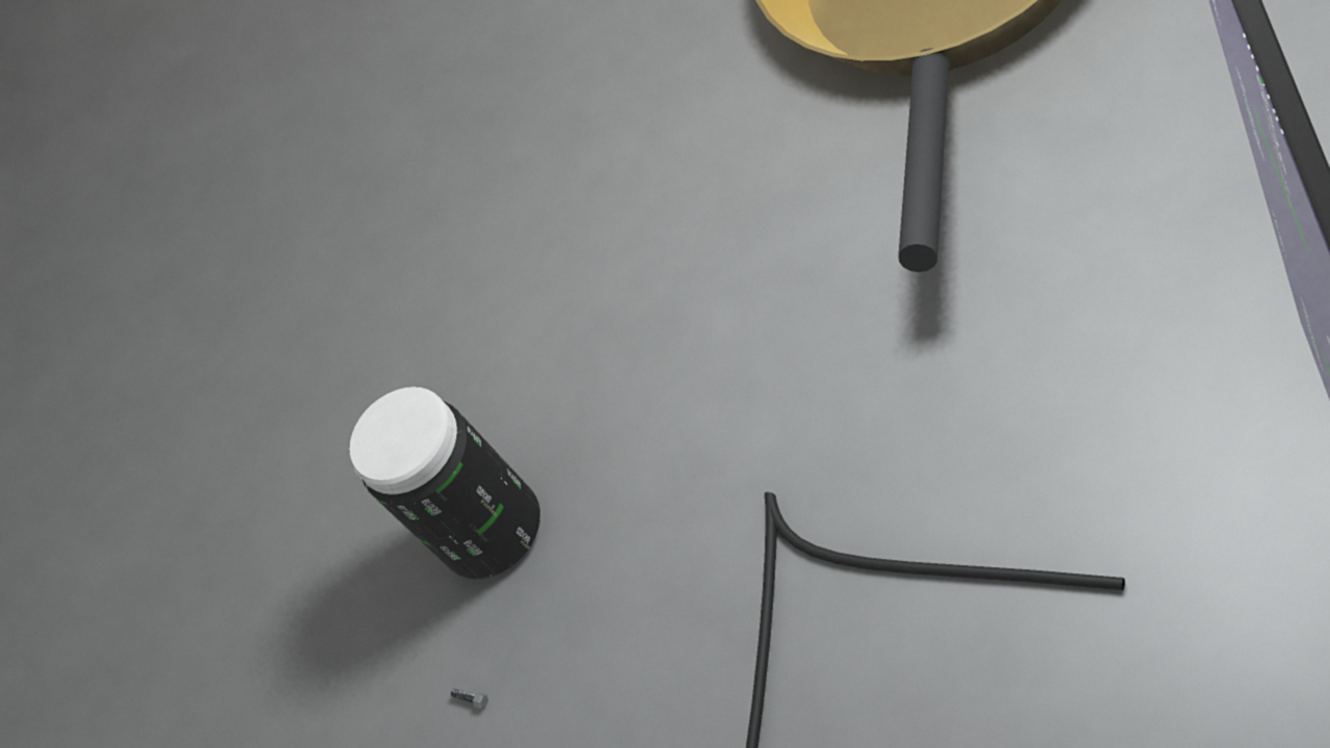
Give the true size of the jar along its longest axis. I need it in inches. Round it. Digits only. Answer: 5
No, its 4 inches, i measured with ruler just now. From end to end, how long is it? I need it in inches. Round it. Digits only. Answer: 4
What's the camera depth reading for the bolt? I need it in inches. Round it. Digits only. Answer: 36
